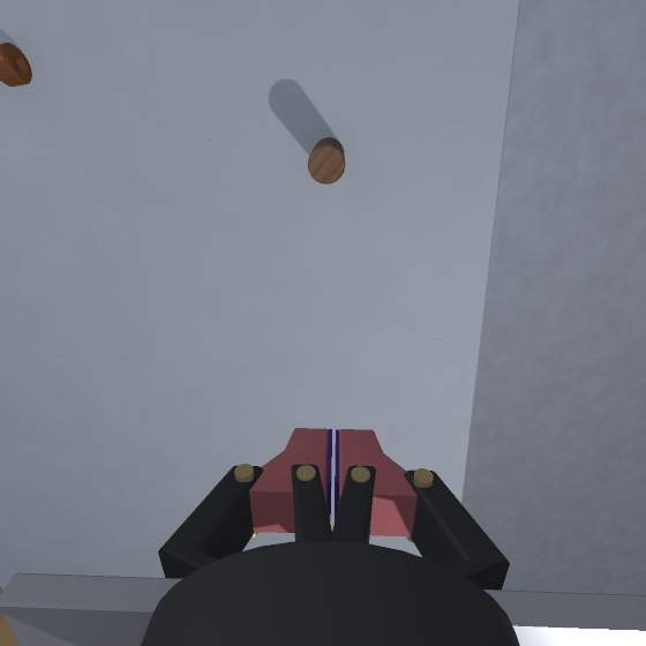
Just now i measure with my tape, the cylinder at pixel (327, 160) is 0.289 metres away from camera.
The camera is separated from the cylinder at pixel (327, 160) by 0.289 metres.
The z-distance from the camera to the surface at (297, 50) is 0.319 metres.
